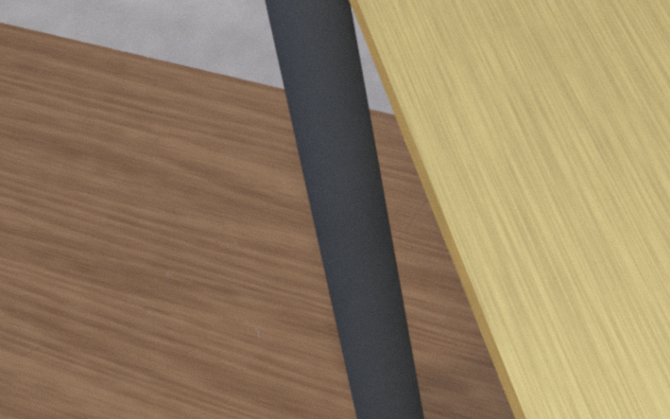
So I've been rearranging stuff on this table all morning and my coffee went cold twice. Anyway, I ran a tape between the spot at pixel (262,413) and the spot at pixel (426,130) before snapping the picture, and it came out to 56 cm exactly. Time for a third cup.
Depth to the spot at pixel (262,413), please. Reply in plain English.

Depth: 77.8 cm.

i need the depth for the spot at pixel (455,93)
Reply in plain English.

Depth: 23.2 cm.

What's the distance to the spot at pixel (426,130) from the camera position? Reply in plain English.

The depth is 22.8 cm.

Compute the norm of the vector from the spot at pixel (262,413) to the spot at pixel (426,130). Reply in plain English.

I get 56 cm.

